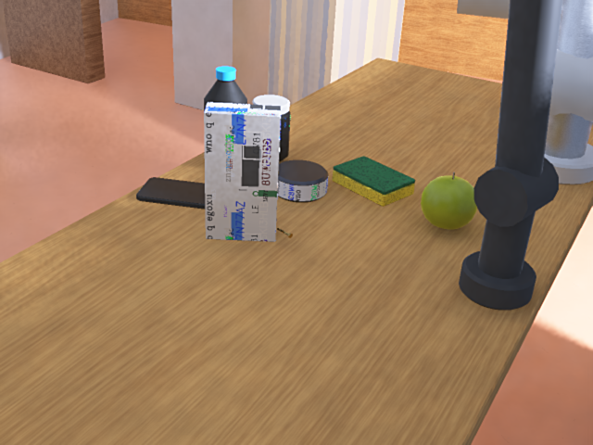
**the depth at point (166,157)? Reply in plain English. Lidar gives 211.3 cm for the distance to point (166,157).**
Relative to the camera, point (166,157) sits at a depth of 211.3 cm.

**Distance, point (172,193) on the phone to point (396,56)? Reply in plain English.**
Taking depth into account, point (172,193) on the phone and point (396,56) are 144.3 cm apart.

